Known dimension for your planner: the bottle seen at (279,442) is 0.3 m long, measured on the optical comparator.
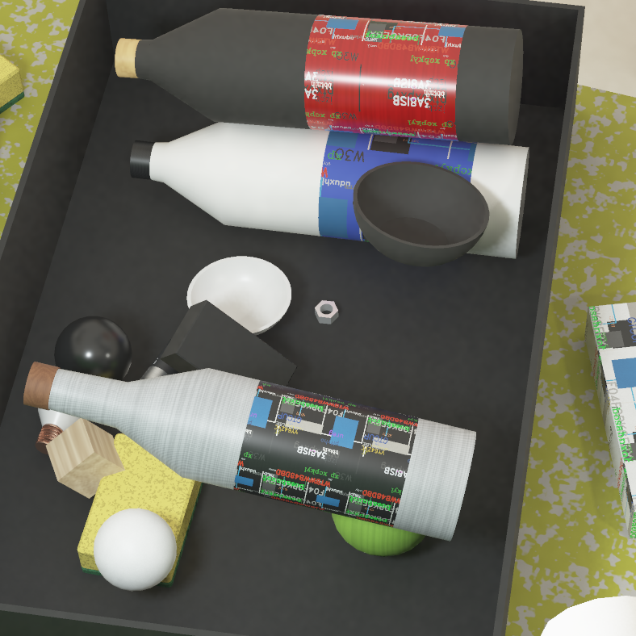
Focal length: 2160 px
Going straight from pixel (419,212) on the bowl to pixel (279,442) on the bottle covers 0.3 m.
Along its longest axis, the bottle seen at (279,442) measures 0.3 m.
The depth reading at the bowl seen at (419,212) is 1.65 m.
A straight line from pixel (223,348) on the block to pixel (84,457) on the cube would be 0.13 m long.
